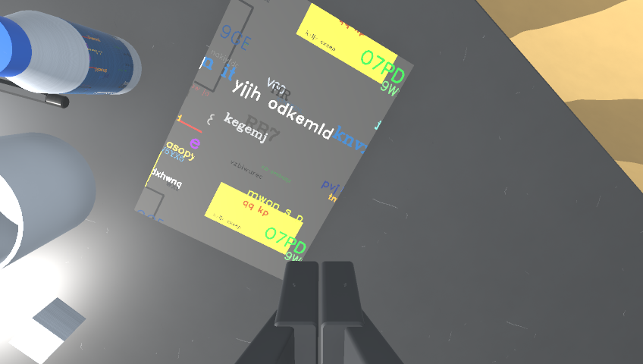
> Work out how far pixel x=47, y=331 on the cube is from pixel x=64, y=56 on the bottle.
9.5 inches.
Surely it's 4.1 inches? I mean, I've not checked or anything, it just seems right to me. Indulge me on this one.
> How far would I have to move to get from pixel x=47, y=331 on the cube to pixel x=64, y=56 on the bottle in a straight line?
9.5 inches.
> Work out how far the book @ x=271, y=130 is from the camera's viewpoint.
11.8 inches.
